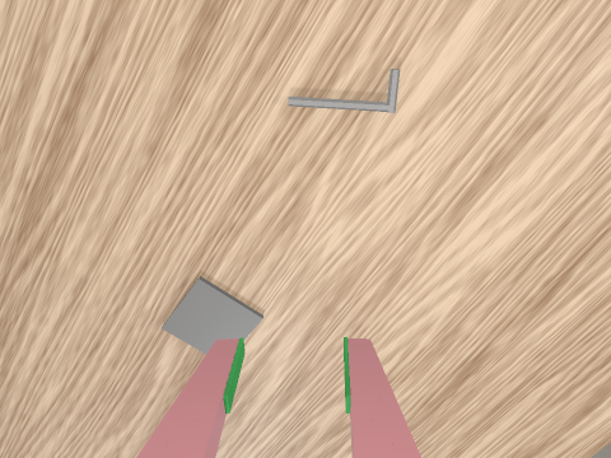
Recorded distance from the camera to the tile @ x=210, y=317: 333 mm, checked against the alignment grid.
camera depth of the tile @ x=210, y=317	333 mm.
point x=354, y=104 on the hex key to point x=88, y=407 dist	332 mm.
